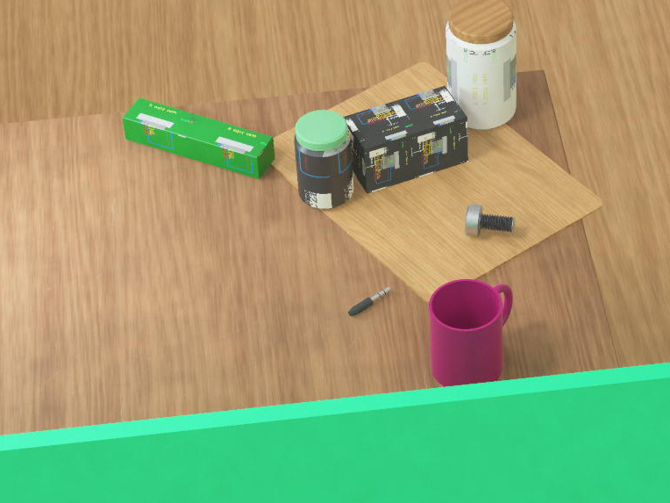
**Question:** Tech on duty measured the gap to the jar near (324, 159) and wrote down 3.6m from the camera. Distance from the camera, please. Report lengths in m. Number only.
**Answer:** 3.6

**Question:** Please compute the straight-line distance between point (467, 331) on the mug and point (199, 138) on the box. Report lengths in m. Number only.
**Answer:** 0.67

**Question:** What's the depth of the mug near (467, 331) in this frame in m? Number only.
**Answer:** 3.3

